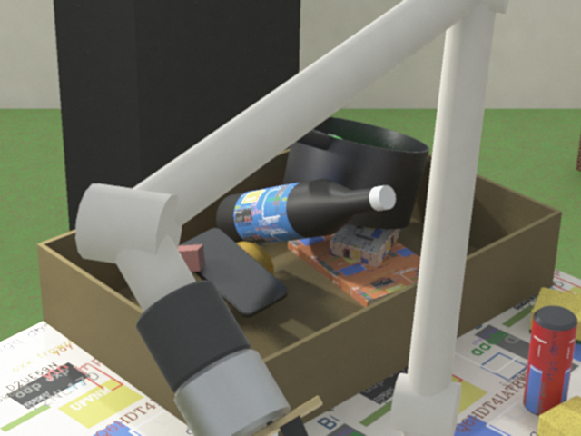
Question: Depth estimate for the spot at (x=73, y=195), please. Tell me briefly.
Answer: That's 3149 millimeters.

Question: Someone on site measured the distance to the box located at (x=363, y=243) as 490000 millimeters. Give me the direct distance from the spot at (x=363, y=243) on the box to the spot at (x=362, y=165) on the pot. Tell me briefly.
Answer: Roughly 135 millimeters.

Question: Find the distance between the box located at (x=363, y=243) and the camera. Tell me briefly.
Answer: 490000 millimeters can't be right. It looks like about 1907 millimeters.

